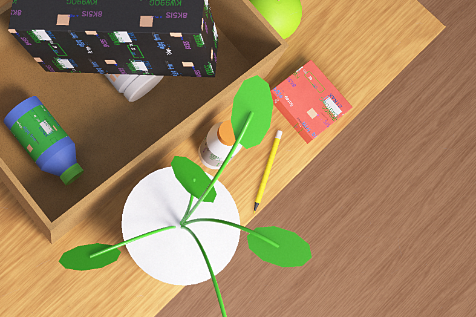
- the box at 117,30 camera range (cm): 90.1
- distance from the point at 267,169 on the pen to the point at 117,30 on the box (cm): 31.9
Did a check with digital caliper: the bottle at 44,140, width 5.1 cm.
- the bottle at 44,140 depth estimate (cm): 95.7
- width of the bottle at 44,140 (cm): 5.1
